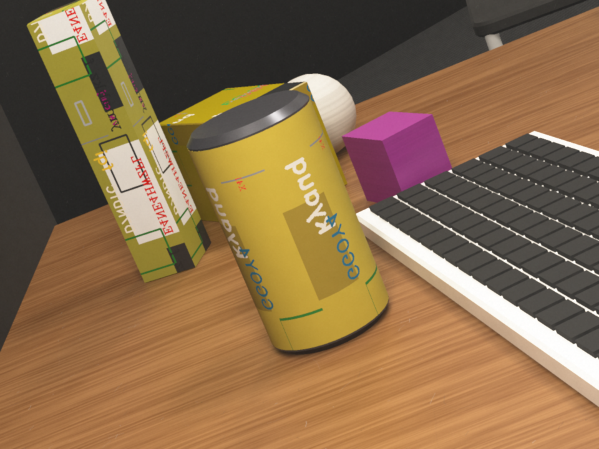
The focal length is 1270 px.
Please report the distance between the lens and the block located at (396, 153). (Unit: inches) 31.2 inches.
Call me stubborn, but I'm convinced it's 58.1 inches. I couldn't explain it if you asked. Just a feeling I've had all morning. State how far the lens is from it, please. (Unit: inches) 31.2 inches.
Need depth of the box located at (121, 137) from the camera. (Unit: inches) 32.8 inches.
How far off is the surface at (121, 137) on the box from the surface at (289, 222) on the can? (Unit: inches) 9.9 inches.
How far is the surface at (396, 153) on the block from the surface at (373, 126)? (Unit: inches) 1.7 inches.
